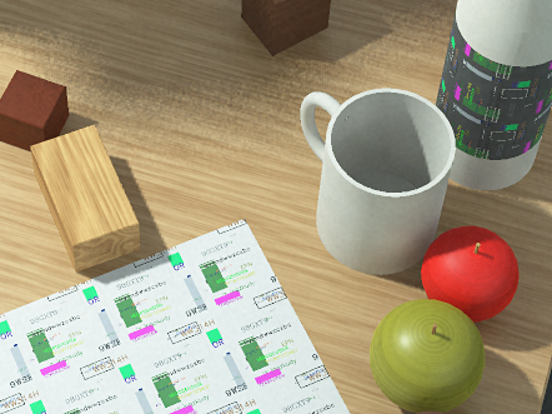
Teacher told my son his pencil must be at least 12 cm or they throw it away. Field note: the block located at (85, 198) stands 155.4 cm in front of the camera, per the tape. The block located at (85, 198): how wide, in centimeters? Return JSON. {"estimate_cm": 7}
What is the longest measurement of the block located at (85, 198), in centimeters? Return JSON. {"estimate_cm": 12.2}
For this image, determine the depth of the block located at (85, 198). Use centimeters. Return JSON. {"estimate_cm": 155.4}
